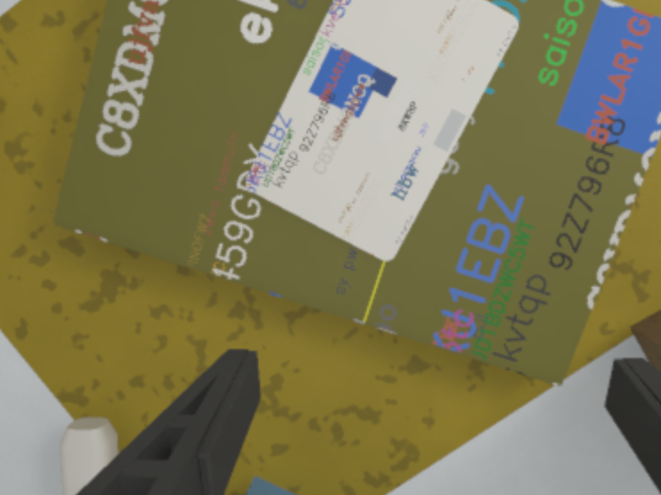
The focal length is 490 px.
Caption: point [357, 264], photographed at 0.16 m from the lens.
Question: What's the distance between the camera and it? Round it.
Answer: 0.16 m.

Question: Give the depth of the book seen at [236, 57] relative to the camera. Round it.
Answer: Around 0.16 m.

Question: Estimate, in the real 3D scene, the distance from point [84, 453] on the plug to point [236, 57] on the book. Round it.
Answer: Around 0.15 m.

